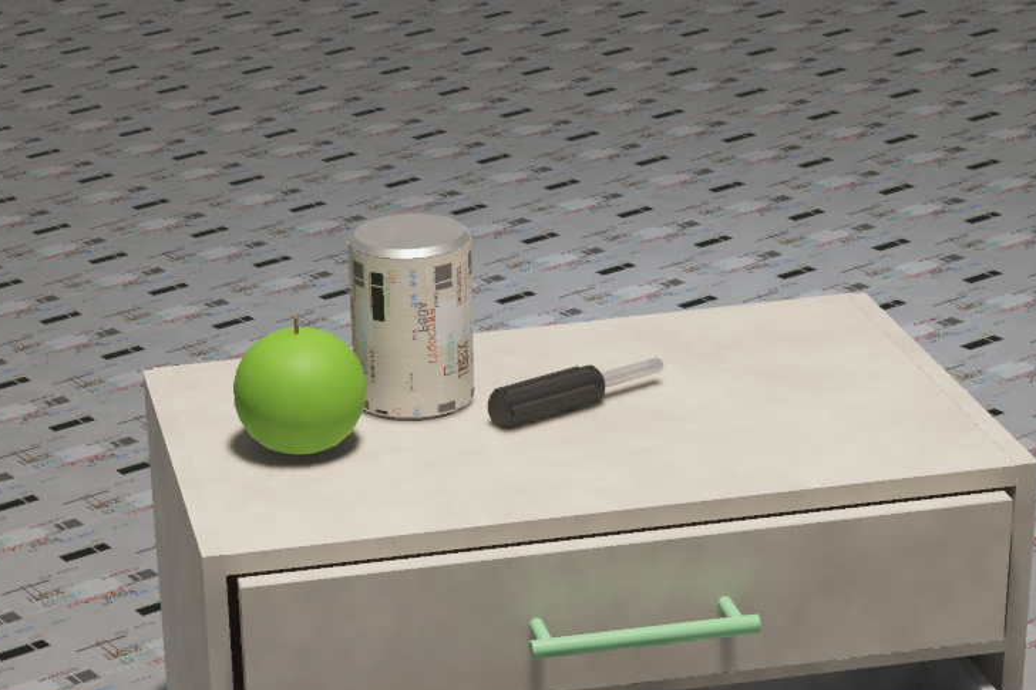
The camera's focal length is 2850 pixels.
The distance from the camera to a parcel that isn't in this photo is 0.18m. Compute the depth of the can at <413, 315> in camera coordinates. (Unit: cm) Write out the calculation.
Real size ≈ 12.5 cm
Edges: (407, 213), (416, 420)
Size in the image = √((416 − 407)² + (420 − 213)²) = 207 px
Depth = focal length × real size / size in the image = 2850 × 12.5 / 207 = 172.1 cm
